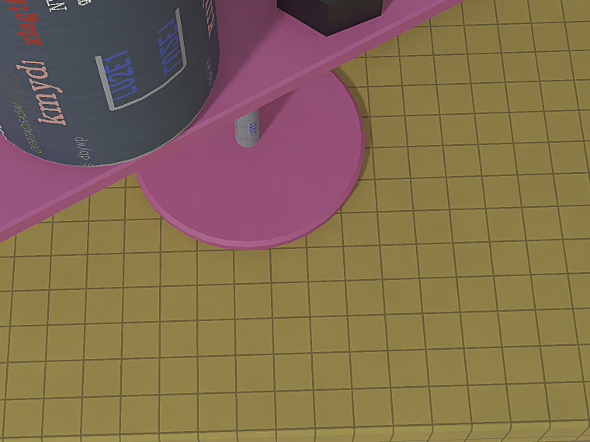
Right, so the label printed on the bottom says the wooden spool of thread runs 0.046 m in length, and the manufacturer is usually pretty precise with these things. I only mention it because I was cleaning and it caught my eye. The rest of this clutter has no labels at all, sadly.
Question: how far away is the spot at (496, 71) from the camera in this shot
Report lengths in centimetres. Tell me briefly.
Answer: It's about 57.8 cm away.

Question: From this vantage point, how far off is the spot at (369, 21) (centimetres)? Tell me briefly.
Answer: That's 35 cm.

